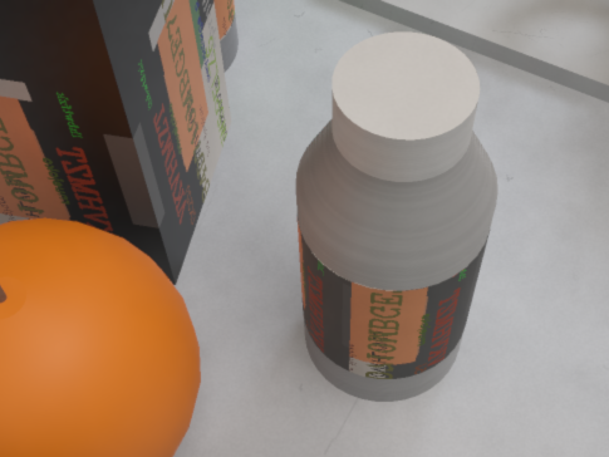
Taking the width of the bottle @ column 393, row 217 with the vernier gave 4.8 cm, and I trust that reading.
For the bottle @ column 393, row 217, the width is 4.8 cm.
